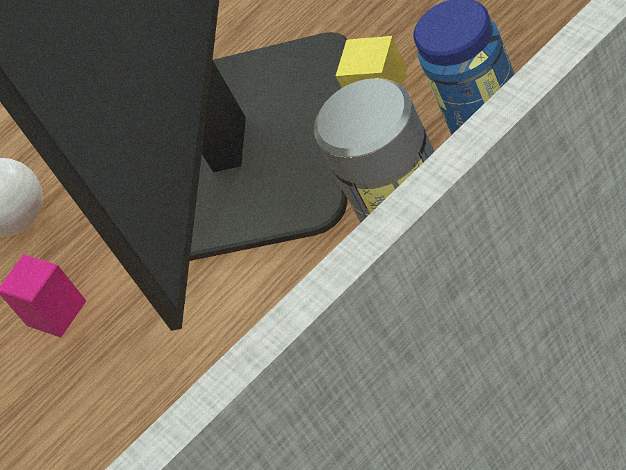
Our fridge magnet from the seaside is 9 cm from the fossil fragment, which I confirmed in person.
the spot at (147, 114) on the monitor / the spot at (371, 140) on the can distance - 16 cm
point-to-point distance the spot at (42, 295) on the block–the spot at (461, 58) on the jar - 37 cm
